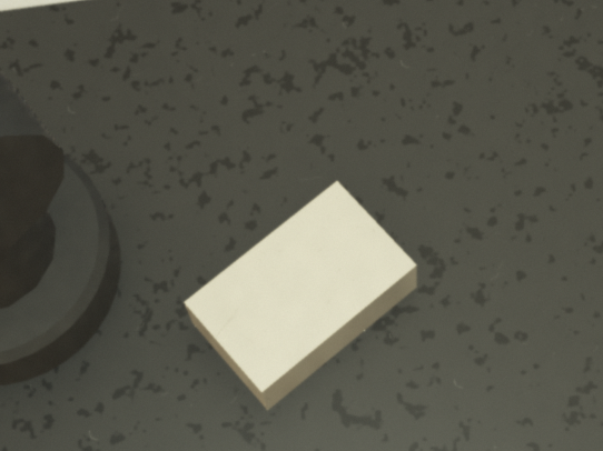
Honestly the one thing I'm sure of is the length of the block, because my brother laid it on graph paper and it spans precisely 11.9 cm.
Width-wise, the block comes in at 7.9 cm.
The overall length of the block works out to 11.9 cm.
